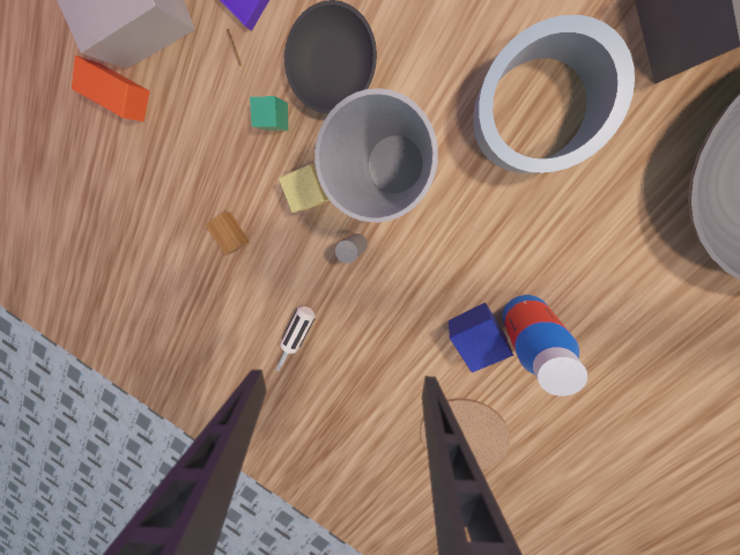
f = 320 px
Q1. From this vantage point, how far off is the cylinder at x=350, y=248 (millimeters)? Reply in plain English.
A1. It's roughly 285 mm from the lens.

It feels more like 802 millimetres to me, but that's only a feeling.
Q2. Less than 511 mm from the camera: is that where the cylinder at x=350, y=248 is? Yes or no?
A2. Yes.

